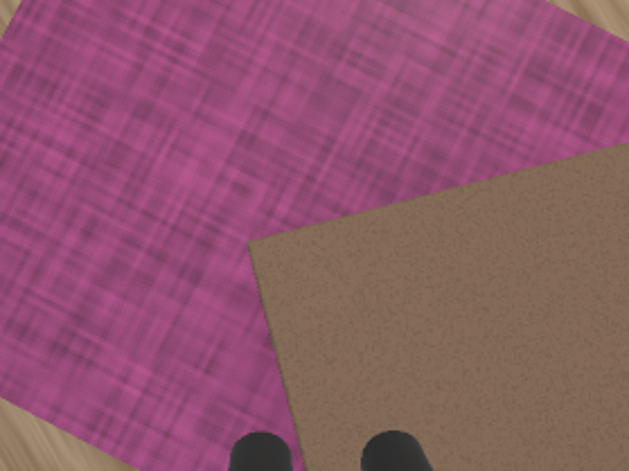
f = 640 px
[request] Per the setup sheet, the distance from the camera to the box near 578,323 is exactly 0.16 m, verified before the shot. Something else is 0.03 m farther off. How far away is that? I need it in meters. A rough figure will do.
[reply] It works out to 0.19 m.
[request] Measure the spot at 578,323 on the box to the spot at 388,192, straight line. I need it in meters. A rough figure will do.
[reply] Measured in 3D, the distance from the spot at 578,323 on the box to the spot at 388,192 is 0.1 m.
